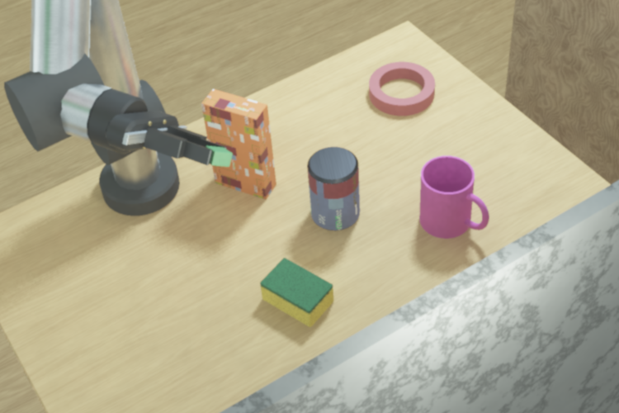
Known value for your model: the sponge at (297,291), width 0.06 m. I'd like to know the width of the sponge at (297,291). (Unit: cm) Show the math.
Real span ~ 6.0 cm (given)
So the width is 6.0 cm.
